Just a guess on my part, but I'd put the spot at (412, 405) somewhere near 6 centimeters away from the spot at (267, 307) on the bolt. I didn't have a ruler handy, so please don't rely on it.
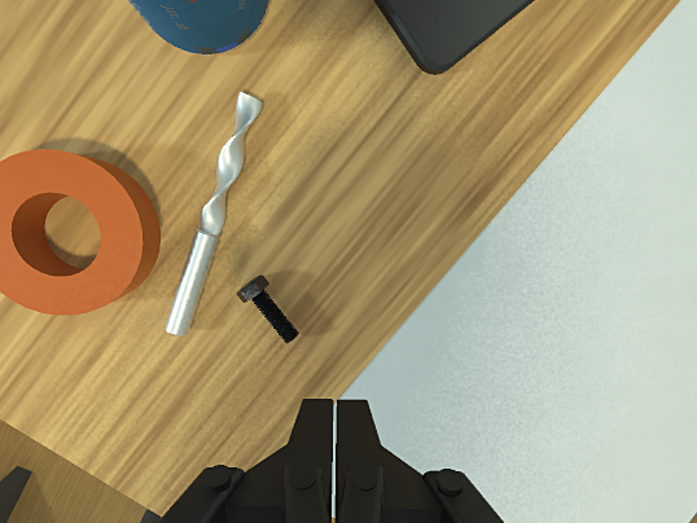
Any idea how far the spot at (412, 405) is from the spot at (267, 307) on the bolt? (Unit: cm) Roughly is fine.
9 centimeters
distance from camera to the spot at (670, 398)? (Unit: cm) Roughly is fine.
21 centimeters
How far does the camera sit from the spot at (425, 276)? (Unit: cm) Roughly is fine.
18 centimeters
